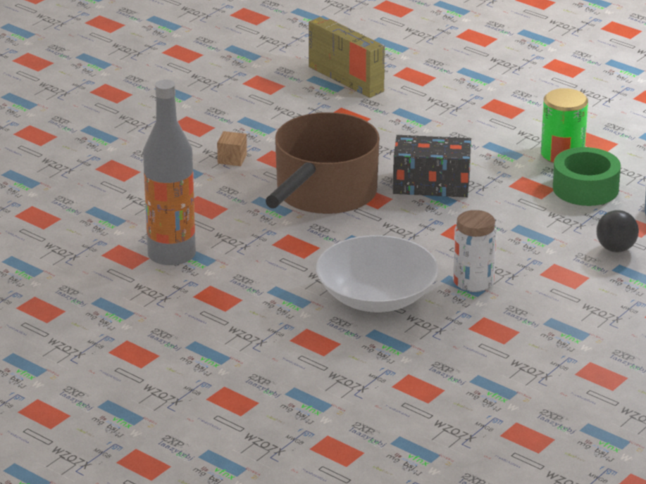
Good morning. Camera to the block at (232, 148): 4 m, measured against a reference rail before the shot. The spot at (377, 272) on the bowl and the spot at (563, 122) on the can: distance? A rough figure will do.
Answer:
roughly 0.5 m
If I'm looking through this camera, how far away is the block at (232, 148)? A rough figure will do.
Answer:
4 m
